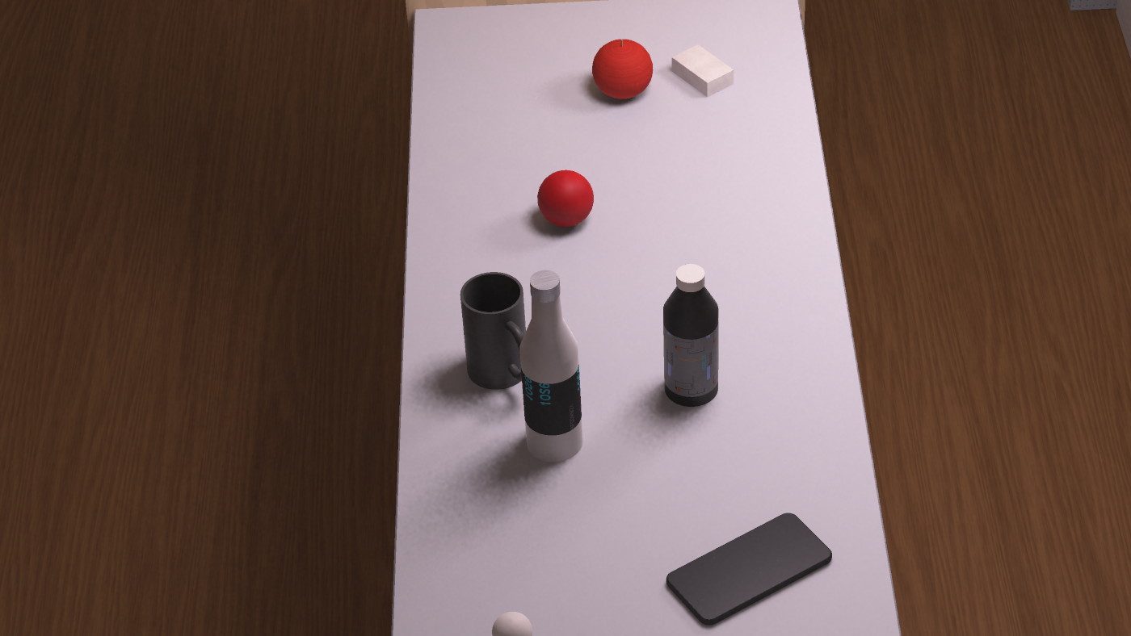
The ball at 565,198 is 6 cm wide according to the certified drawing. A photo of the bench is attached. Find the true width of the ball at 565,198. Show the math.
Actual size ≈ 6.0 cm (from the question)
Answer: 6.0 cm
